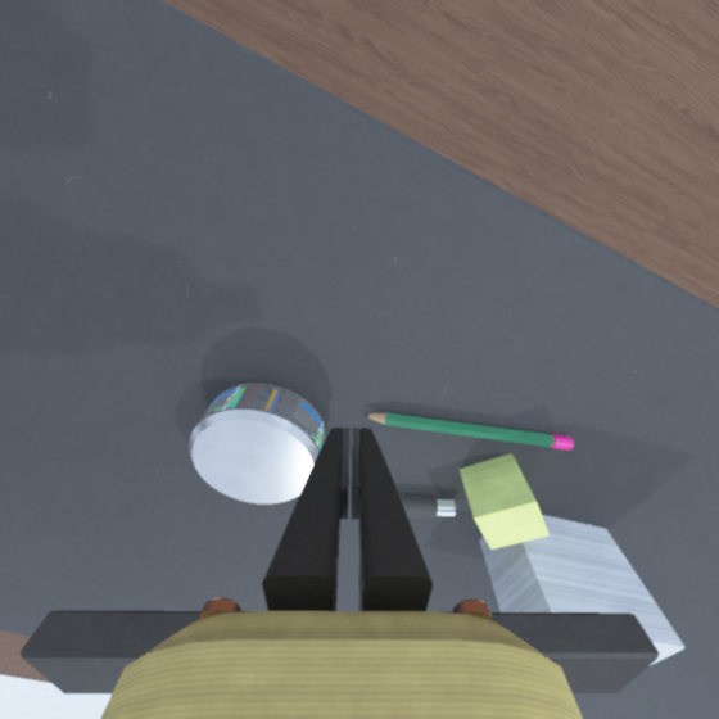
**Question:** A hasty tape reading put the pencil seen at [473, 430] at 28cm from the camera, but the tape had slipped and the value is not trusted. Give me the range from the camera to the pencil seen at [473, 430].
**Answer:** 21.5cm

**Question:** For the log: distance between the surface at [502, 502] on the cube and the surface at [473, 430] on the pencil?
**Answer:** 5cm

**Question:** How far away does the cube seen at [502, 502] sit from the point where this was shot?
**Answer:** 21cm

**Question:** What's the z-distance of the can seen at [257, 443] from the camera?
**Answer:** 19.1cm

